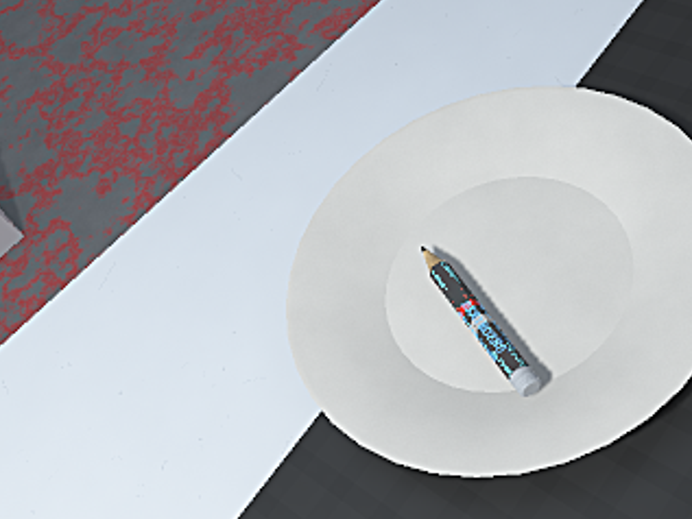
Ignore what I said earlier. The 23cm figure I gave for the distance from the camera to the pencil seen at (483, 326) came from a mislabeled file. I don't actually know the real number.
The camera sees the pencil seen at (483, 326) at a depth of 37.7cm.
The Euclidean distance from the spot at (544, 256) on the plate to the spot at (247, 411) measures 14.9cm.
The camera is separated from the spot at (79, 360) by 47.6cm.
